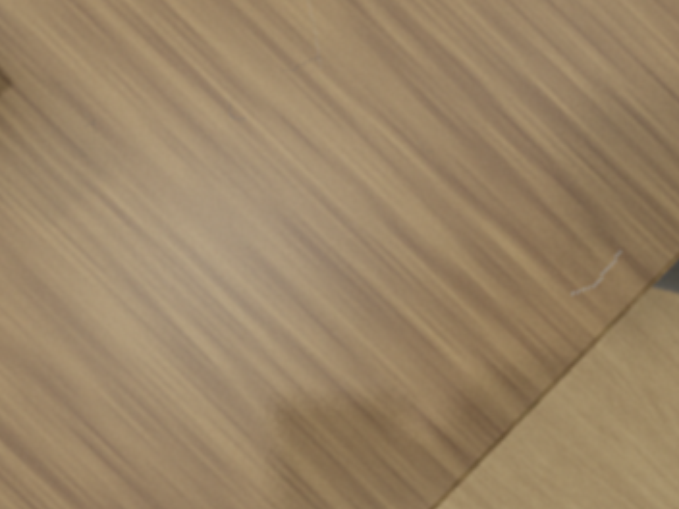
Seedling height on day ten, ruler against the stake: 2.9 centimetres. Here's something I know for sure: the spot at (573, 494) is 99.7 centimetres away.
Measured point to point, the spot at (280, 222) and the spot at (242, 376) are 4.4 centimetres apart.
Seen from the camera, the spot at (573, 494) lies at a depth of 99.7 centimetres.
